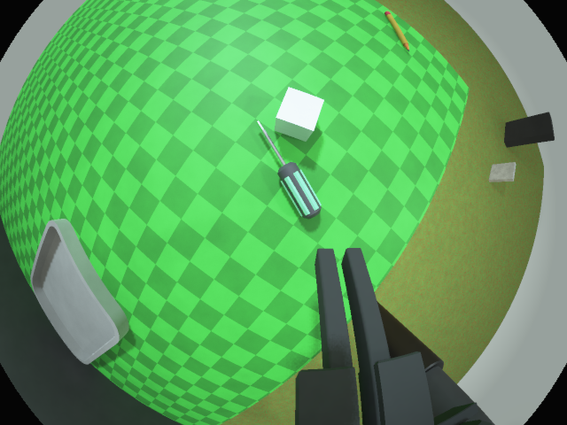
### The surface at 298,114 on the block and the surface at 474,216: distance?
83 in

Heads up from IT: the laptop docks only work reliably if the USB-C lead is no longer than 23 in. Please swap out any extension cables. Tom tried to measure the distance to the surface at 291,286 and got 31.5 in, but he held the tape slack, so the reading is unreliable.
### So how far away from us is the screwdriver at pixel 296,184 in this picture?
6.4 in

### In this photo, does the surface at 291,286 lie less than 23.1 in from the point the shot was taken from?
yes

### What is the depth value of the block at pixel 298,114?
5.8 in

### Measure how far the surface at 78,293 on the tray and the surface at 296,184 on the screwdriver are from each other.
13.3 in

